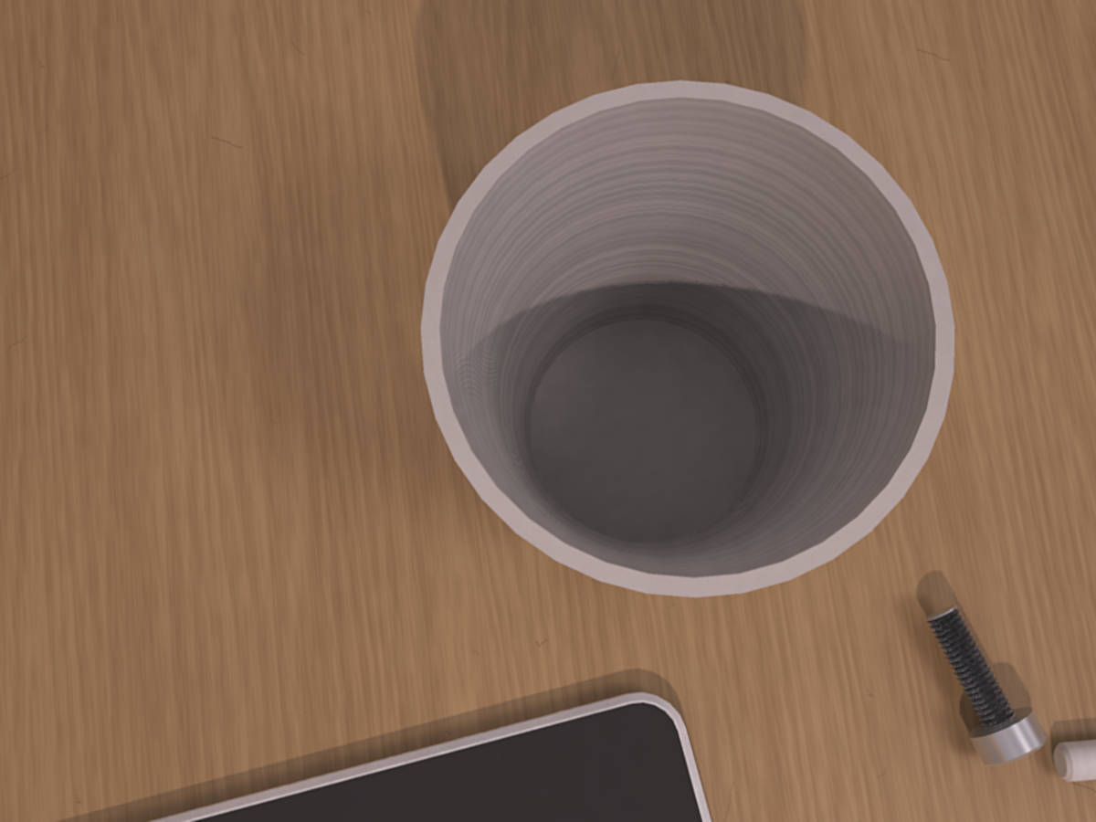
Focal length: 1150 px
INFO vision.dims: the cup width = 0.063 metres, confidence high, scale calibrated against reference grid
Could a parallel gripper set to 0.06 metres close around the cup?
no
